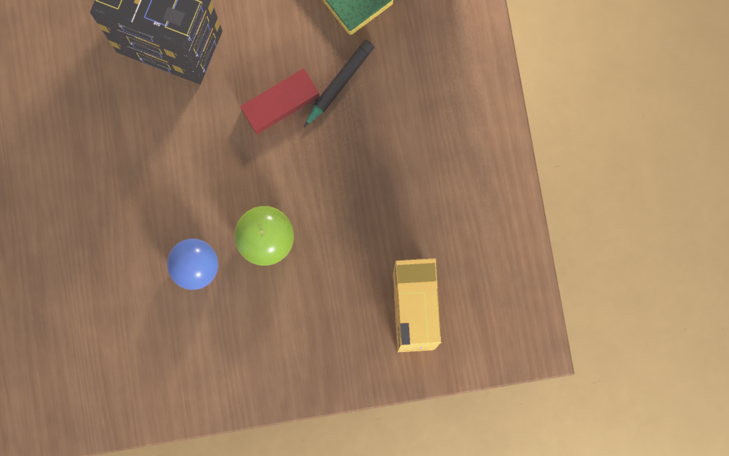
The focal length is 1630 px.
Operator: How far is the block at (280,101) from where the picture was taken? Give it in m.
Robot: 1.84 meters.
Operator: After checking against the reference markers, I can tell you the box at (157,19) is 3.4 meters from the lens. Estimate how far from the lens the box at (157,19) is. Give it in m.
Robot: 3.4 meters.
